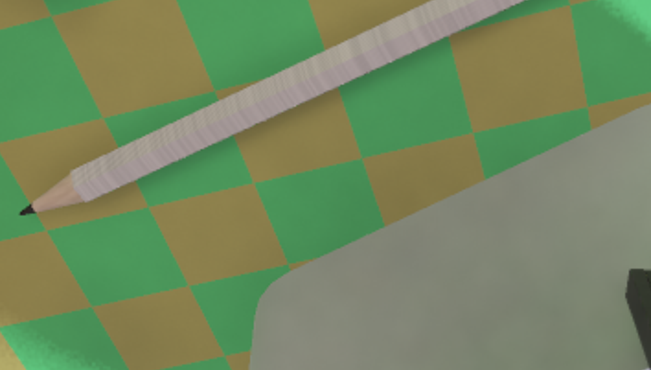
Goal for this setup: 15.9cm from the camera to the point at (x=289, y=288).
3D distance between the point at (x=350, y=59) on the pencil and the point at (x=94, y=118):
5.3cm
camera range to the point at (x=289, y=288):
22cm
